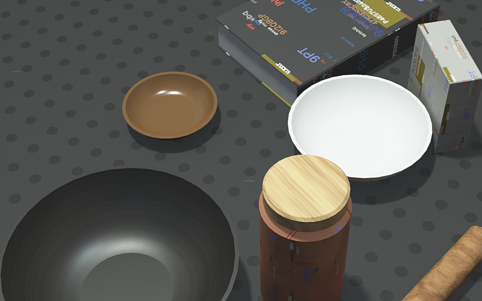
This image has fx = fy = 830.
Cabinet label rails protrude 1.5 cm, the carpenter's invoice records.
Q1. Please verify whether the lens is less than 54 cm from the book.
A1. no

